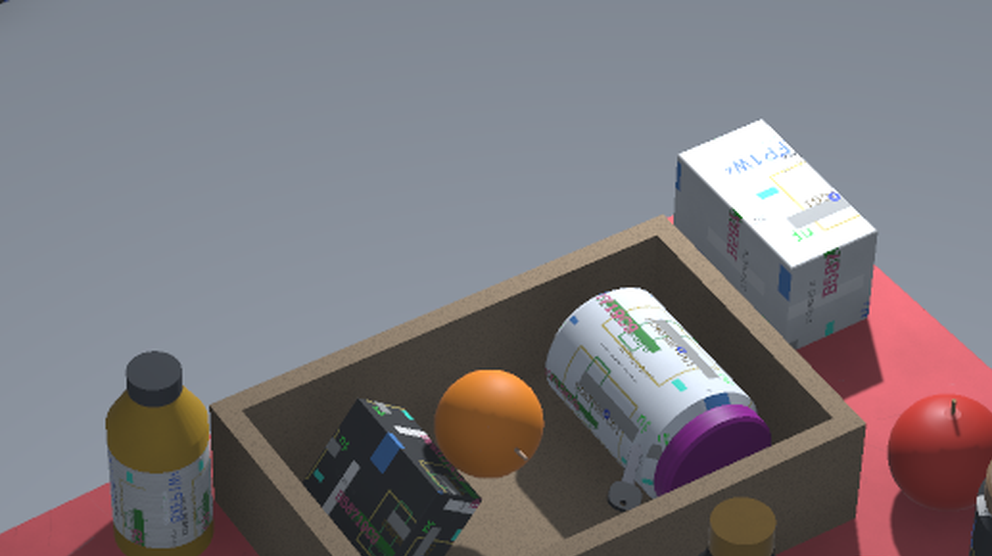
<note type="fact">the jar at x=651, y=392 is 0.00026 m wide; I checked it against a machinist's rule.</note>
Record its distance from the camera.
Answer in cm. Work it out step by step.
0.00026 m can't be right, so I'll go by the picture.
True span: about 7.7 cm
Edges: (601, 442), (703, 350)
Span in pixels = sqrt((703 - 601)^2 + (442 - 350)^2) = 137 px
Focal length: about 4070 px
Distance = focal length * true span / span in pixels = 4070 * 7.7 / 137 = 228.8 cm
